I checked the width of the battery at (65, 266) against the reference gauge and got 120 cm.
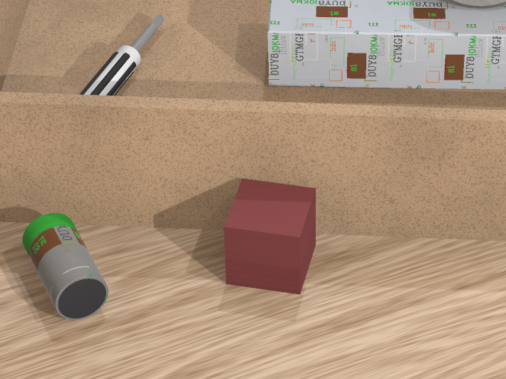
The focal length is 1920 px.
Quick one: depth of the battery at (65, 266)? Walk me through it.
120 cm can't be right, so I'll go by the picture.
Physical span ≈ 2.5 cm
Endpoints: (40, 278), (89, 254)
Apparent span = √((89 - 40)² + (278 - 254)²) = 55 px
Distance from the camera = focal length · physical span / apparent span = 1920 · 2.5 / 55 = 87.3 cm
